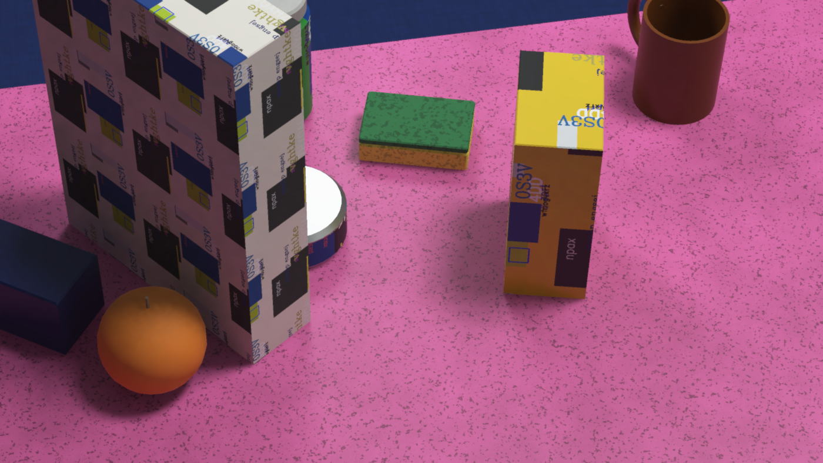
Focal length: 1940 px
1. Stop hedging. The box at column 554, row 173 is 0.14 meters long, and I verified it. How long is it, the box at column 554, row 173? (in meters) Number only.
0.14
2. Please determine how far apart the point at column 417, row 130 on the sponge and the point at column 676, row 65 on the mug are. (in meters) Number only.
0.16
